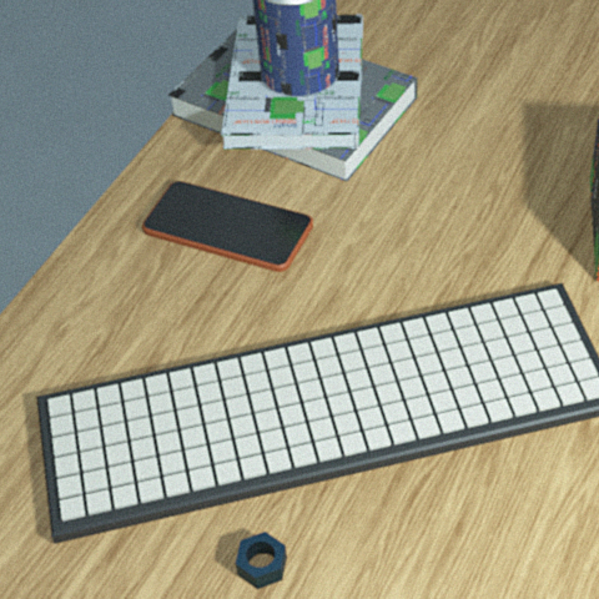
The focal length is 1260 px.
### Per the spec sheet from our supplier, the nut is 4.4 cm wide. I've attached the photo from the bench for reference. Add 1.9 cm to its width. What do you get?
6.3 cm

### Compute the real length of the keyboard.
roughly 54 cm

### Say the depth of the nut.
roughly 111.6 cm

